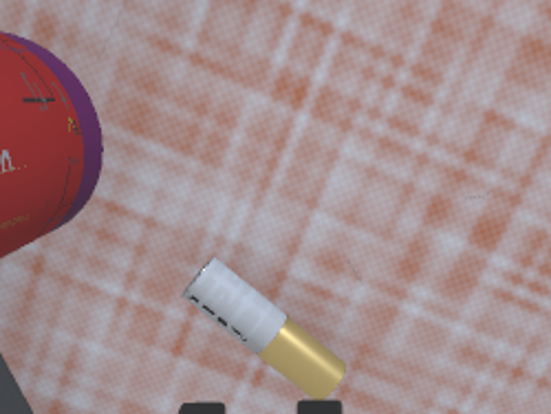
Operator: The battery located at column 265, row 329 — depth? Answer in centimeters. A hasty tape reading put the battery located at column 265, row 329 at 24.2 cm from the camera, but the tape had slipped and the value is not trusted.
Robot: 16.5
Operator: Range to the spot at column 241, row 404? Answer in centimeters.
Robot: 18.5
